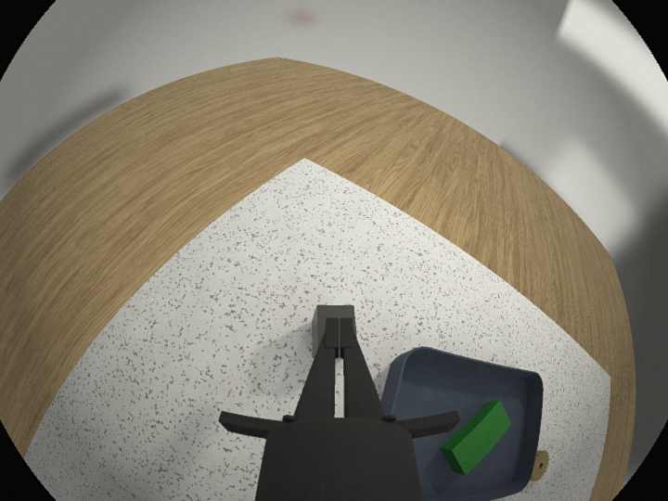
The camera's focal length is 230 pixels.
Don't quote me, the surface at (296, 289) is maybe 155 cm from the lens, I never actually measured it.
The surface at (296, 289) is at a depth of 23 cm.
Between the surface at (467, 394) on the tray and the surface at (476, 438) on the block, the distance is 5 cm.
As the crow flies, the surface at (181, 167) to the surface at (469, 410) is 183 cm.
